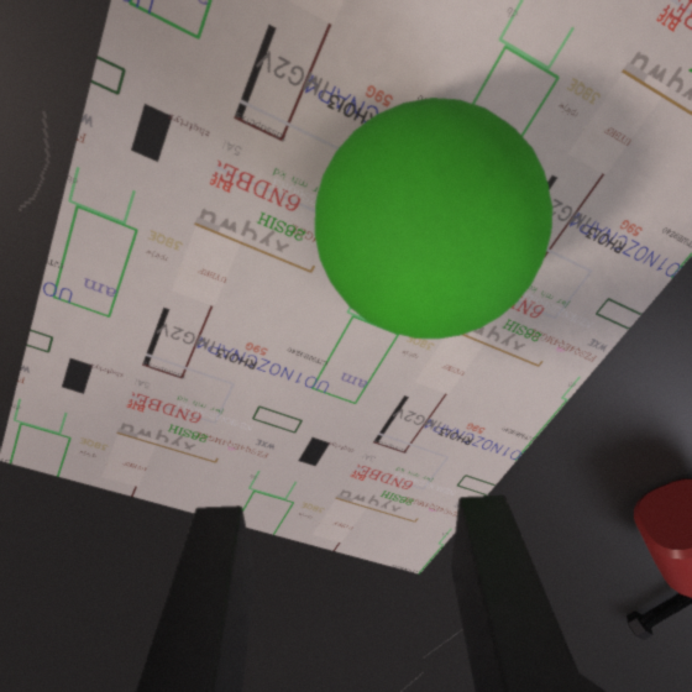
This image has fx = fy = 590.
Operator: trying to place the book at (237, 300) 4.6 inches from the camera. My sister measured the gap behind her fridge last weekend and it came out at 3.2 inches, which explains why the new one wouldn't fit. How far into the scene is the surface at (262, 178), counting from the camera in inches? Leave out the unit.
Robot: 4.9
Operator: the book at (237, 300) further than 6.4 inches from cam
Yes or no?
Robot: no
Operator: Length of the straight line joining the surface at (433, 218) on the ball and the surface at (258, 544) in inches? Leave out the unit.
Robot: 6.5
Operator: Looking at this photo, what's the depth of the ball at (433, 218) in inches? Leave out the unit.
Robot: 3.5
